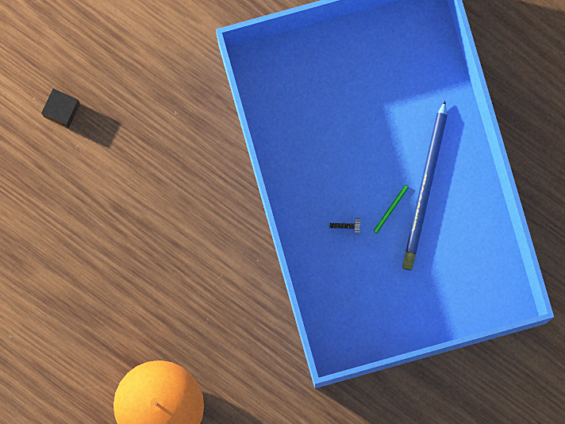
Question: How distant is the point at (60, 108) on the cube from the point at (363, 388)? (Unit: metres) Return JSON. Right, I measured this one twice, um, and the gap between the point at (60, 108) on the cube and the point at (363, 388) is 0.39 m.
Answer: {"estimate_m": 0.39}

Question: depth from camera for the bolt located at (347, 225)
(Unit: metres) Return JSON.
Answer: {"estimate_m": 2.59}

